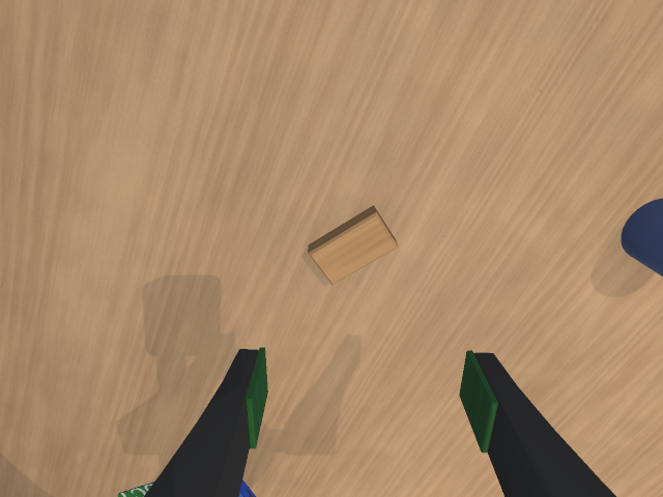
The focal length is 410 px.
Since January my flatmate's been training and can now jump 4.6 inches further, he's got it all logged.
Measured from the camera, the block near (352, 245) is 7.5 inches away.
